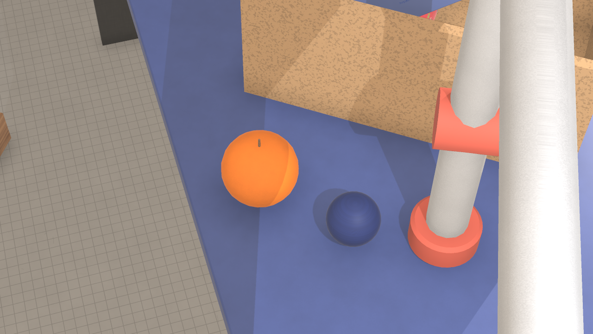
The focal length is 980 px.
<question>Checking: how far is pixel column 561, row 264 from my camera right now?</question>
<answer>19.6 inches</answer>
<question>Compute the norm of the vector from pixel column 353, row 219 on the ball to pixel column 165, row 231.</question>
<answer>40.6 inches</answer>
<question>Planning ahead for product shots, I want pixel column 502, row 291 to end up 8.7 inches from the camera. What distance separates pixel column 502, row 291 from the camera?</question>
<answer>19.9 inches</answer>
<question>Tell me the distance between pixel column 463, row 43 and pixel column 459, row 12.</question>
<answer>17.8 inches</answer>
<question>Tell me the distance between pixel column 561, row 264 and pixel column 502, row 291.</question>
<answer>1.3 inches</answer>
